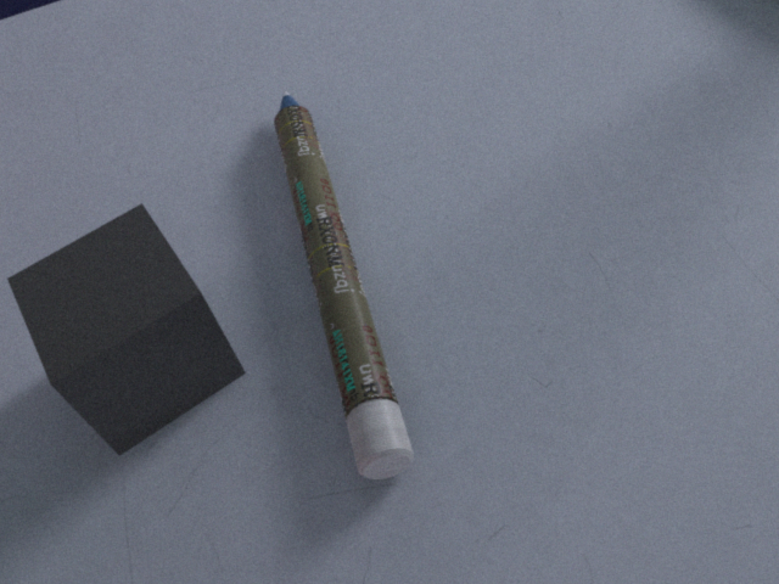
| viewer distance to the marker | 18.8 centimeters |
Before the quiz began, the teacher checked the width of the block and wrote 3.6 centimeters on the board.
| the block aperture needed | 3.6 centimeters |
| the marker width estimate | 1.2 centimeters |
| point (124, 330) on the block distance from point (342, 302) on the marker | 5.3 centimeters |
